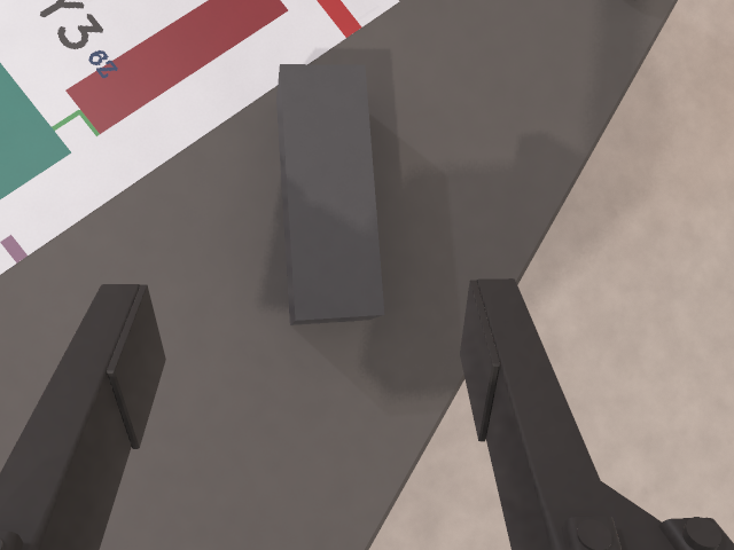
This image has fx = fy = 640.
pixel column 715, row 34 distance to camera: 115.6 cm
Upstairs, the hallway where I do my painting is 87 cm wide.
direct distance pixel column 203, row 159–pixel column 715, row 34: 121.4 cm
